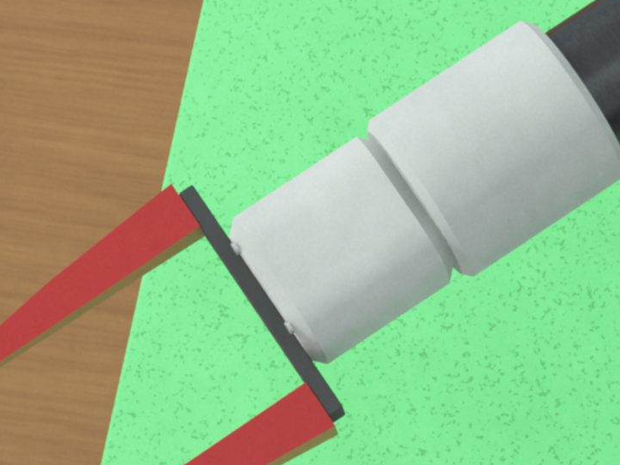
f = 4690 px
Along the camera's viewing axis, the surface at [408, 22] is 1.97 meters out.
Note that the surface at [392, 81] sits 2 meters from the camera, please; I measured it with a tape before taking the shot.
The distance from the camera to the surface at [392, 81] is 2 meters.
